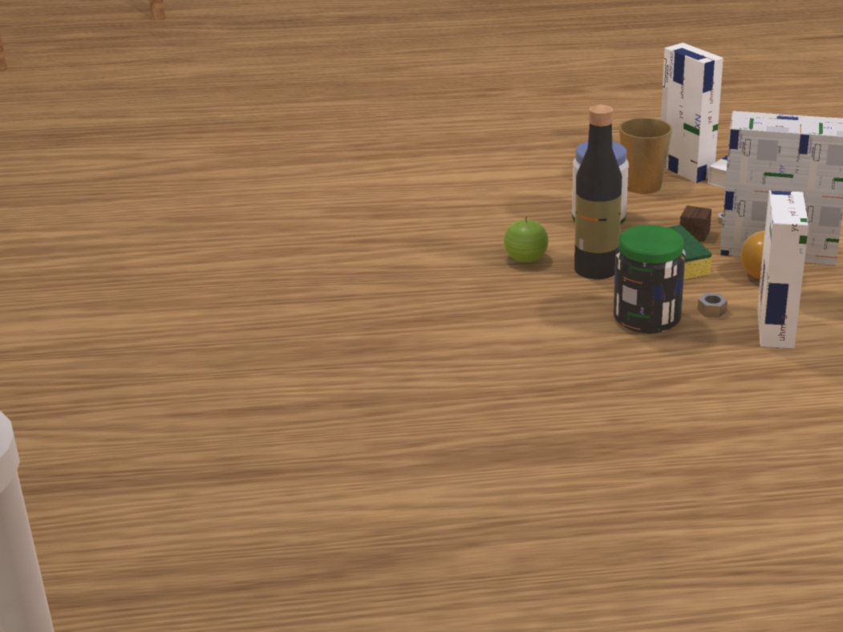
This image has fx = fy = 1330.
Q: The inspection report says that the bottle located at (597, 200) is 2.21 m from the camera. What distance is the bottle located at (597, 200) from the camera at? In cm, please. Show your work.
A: Distance from the camera = 221.0 cm (given)
No estimate is needed, so the answer is 221.0 cm.
